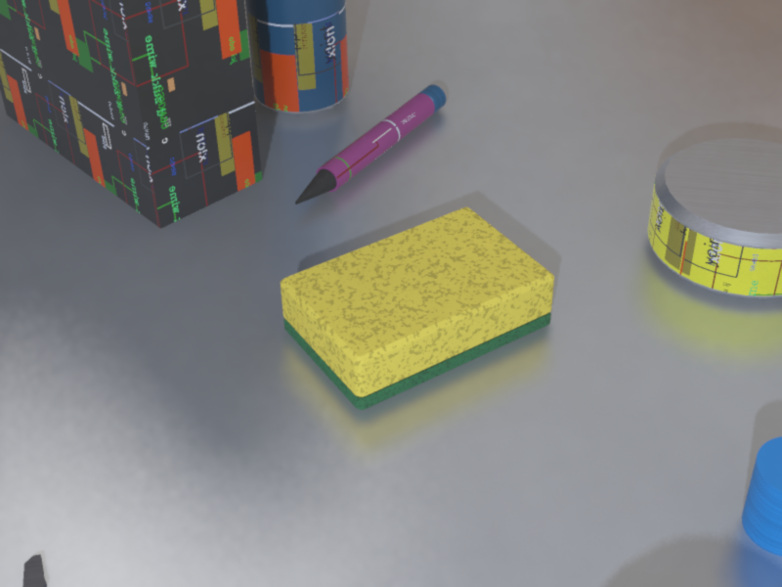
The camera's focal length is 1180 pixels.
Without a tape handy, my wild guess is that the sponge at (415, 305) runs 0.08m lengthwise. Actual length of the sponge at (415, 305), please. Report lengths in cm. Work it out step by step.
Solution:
Depth ≈ 49.1 cm
Endpoints: (306, 352), (524, 252)
Span in pixels = √((524 − 306)² + (352 − 252)²) = 240 px
Actual span = depth × span in pixels / focal length = 49.1 × 240 / 1180 = 10.0 cm
